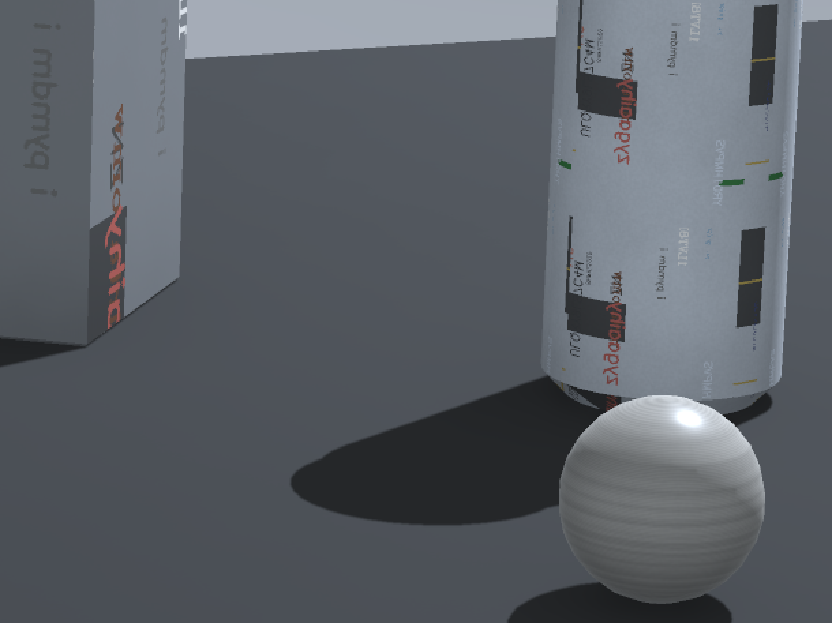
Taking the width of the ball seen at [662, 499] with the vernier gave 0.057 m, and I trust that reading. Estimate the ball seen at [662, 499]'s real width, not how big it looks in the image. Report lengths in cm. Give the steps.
Actual size ≈ 5.7 cm (as stated)
Answer: 5.7 cm
